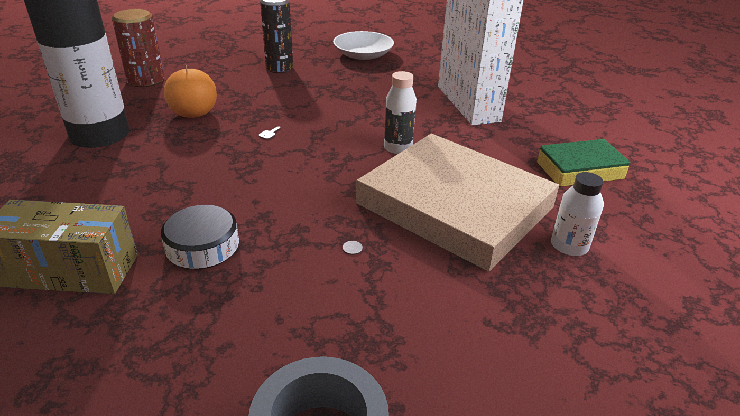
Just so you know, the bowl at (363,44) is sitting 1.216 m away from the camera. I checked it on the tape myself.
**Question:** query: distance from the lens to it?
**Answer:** 1.216 m.

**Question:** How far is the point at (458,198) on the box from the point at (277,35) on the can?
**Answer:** 0.536 m.

